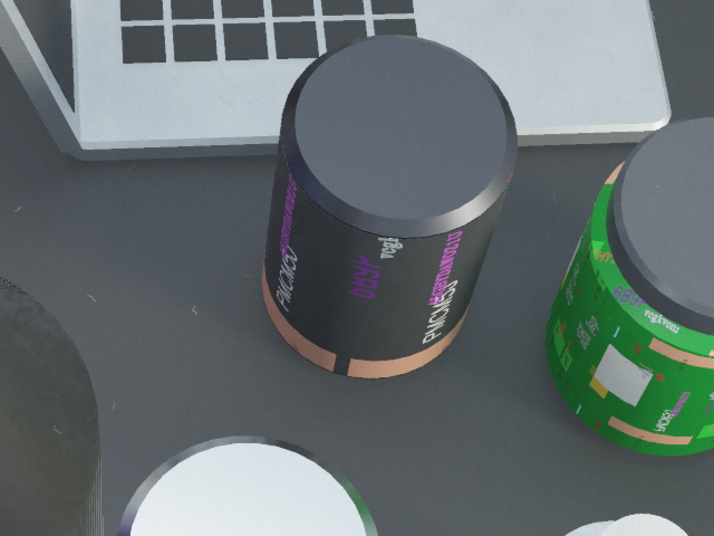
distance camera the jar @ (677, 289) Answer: 0.593m
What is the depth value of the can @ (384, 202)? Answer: 0.591m
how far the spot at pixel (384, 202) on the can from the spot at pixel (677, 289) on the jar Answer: 0.092m
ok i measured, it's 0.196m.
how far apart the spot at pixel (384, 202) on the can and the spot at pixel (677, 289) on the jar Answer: 0.196m
